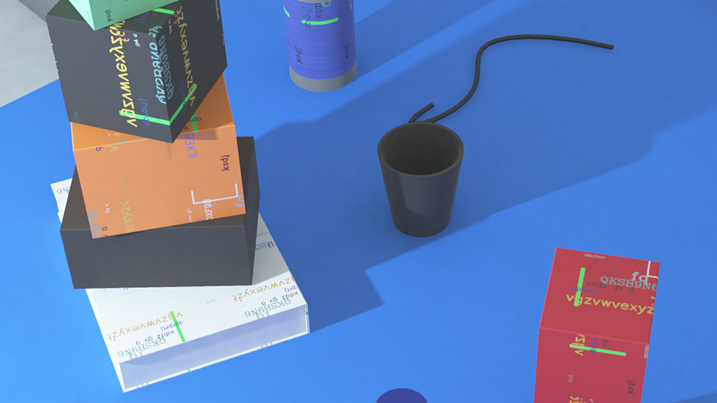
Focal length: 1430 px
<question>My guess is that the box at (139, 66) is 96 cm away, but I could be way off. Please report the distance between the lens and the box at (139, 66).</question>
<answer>Around 98.7 cm.</answer>
